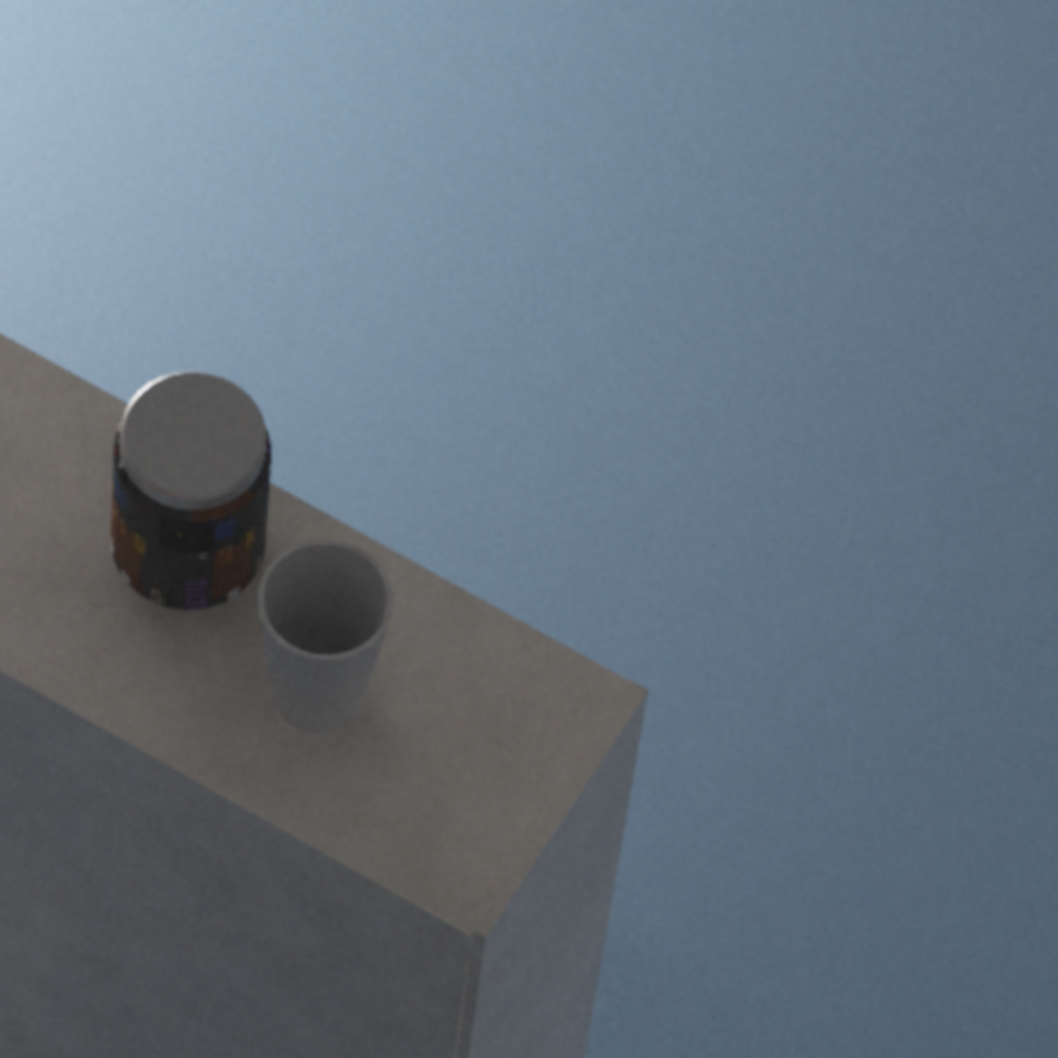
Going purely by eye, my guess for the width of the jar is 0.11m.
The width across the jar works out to 0.08m.
